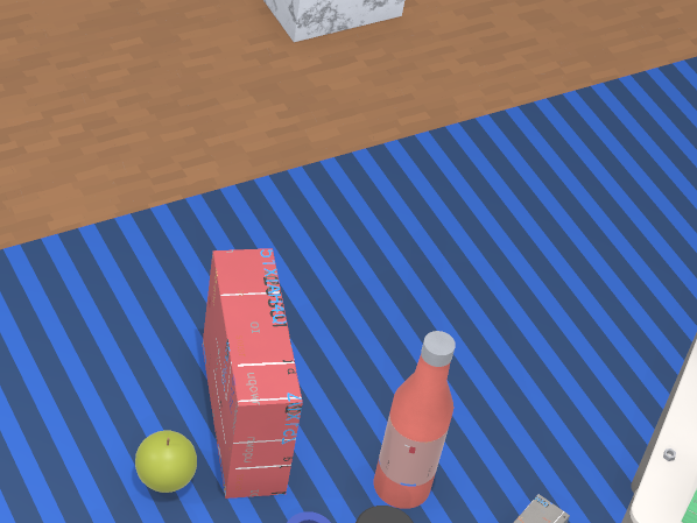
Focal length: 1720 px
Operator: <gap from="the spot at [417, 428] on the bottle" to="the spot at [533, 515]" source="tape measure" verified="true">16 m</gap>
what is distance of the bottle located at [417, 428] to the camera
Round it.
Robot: approximately 167 centimetres
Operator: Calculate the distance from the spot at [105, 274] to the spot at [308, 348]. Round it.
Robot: approximately 25 centimetres
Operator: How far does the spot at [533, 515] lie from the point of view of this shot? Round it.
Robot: approximately 173 centimetres
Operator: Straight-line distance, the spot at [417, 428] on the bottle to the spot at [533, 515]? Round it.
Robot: Roughly 16 centimetres. The 16 m figure must have the wrong number or unit.
